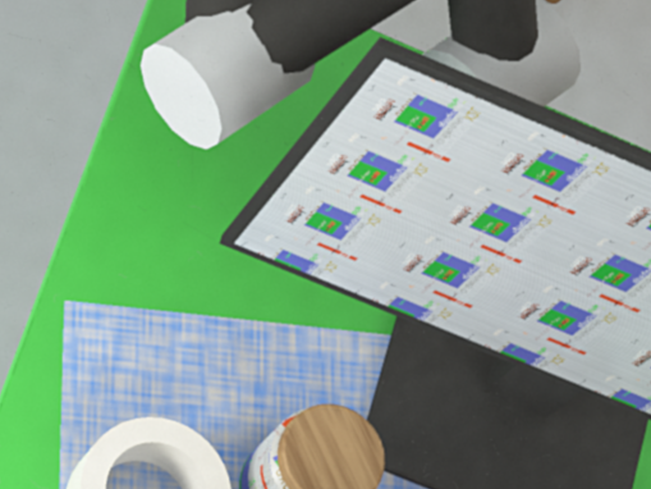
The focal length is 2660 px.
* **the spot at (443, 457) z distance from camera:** 2.05 metres.
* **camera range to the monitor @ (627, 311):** 1.87 metres.
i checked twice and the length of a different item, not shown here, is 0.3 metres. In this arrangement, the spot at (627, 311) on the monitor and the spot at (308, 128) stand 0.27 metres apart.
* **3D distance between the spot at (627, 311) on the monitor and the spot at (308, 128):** 0.27 metres.
